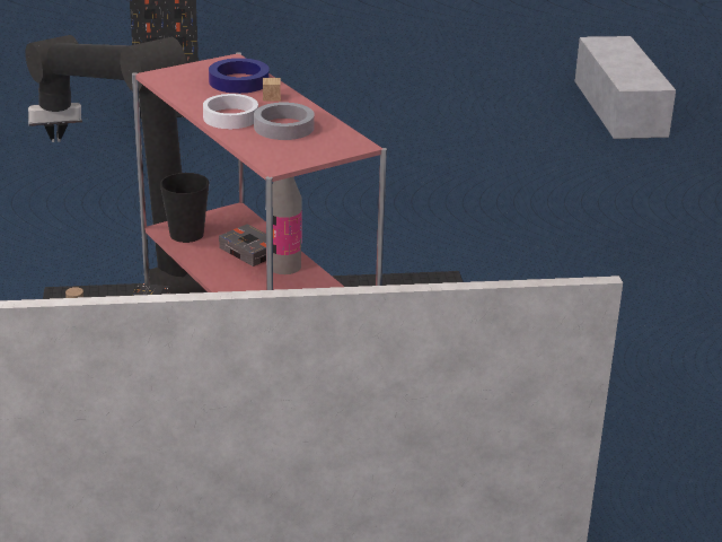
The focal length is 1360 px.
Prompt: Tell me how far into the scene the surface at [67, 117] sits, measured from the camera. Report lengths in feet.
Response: 10.1 feet

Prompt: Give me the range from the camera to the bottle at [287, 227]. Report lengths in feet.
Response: 7.8 feet

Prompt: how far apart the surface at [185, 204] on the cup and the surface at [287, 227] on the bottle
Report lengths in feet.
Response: 0.7 feet

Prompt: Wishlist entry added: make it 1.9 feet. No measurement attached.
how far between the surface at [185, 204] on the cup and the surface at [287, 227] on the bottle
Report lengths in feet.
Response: 0.7 feet

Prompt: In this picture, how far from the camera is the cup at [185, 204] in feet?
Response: 8.1 feet

